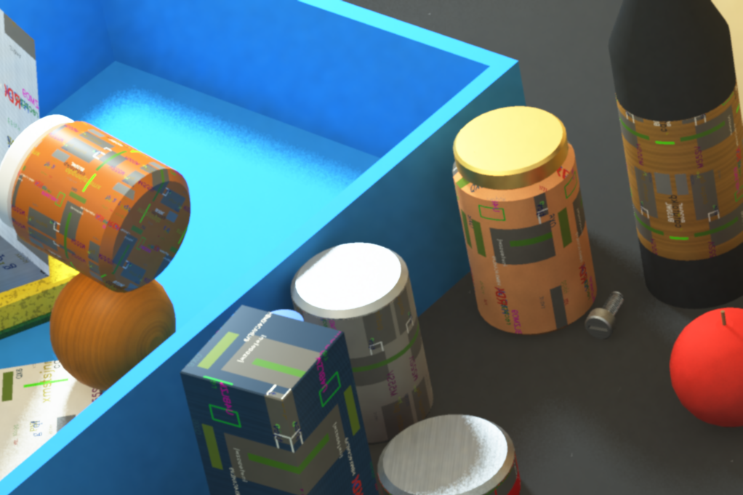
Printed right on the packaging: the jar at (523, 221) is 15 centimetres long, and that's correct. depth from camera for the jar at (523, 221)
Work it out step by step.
Physical size ≈ 15.0 cm (given)
Opposite edges: (503, 108), (545, 333)
Size in pixels = √((545 − 503)² + (333 − 108)²) = 229 px
Focal length ≈ 4090 px
Distance from the camera = focal length × physical size ÷ size in pixels = 4090 × 15.0 ÷ 229 = 267.9 cm
